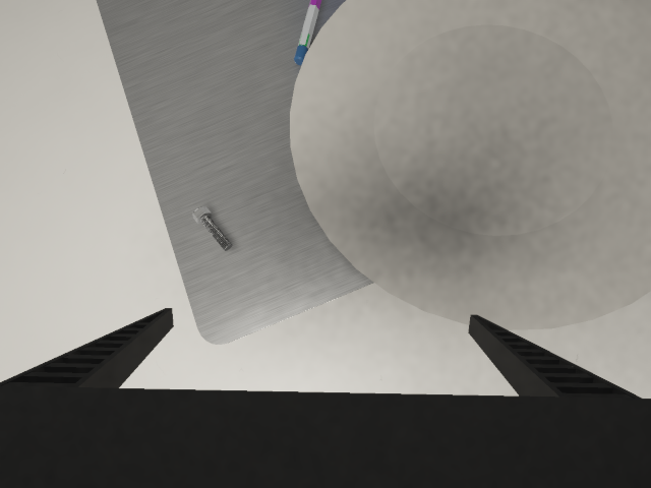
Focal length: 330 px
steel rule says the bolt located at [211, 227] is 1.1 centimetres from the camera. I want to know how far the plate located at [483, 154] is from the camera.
20.2 centimetres
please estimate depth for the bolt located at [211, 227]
About 20.3 centimetres, going by the photo. Is 1.1 centimetres a typo?
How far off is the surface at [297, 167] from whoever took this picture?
19.9 centimetres
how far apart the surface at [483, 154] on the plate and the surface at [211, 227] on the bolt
17.3 centimetres
